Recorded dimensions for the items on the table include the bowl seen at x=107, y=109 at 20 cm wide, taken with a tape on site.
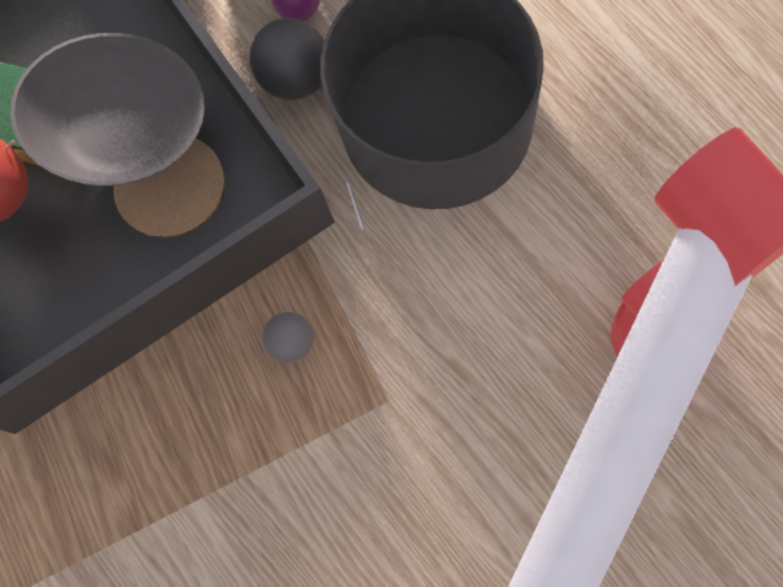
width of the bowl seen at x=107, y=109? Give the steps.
Physical size = 20.0 cm (given)
There's nothing to calculate: the width is 20.0 cm.
